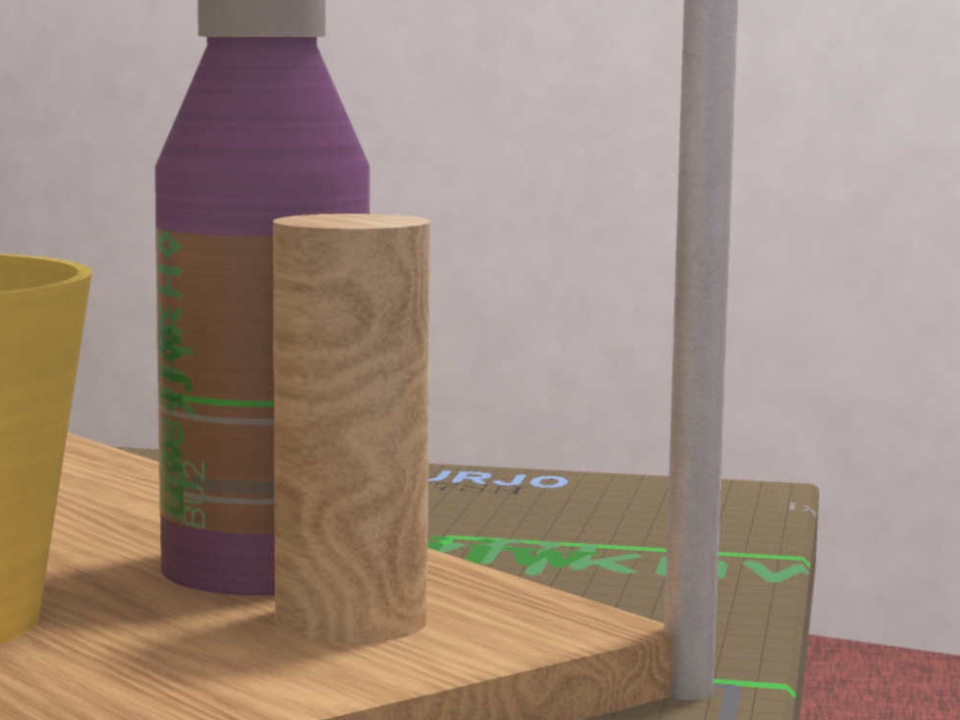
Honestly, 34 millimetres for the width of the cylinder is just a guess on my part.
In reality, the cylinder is 33 millimetres wide.
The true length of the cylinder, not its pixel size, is 93 millimetres.
